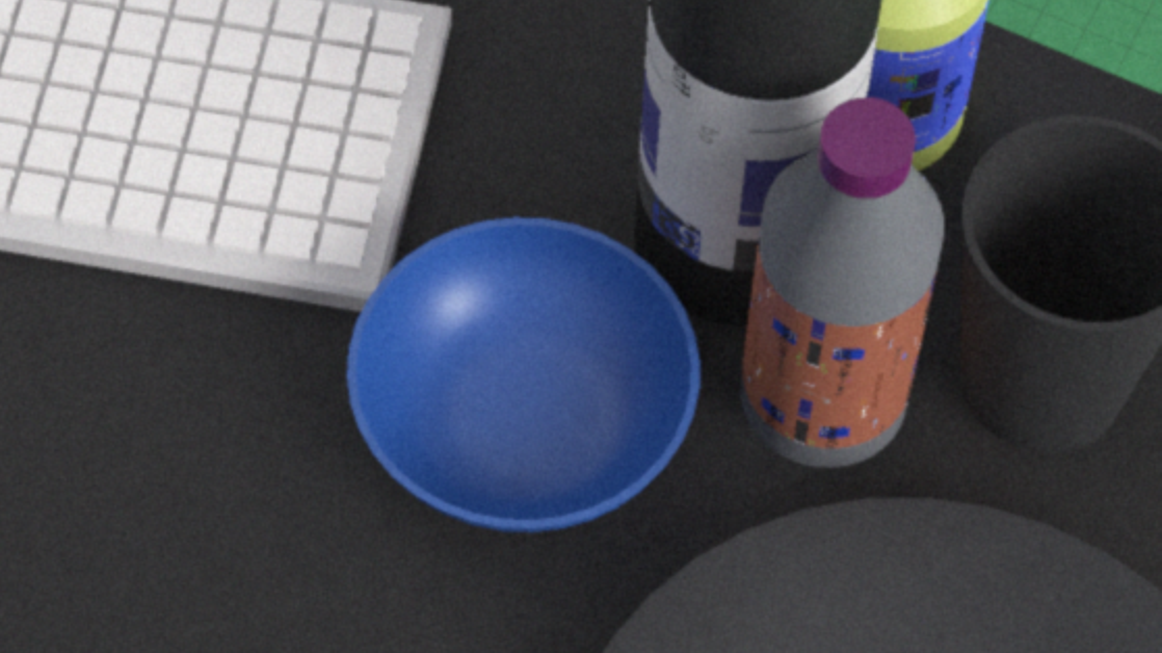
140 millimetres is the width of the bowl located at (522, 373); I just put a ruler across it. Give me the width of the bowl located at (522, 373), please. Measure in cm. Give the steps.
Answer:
Physical span: about 14.0 cm (your figure)
Answer: 14.0 cm
